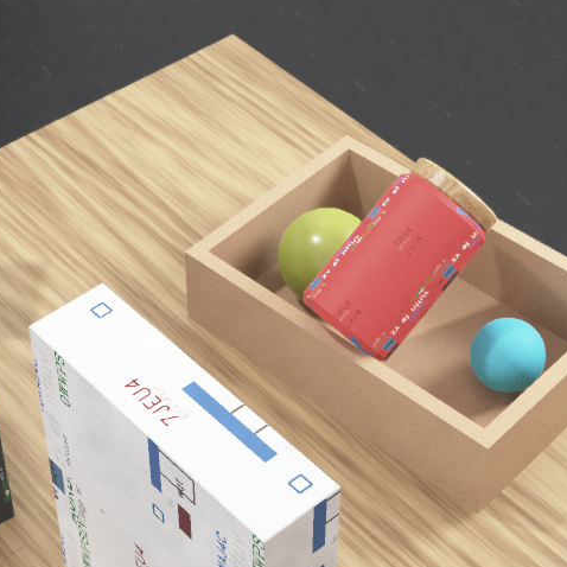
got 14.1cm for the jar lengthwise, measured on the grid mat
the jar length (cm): 14.1
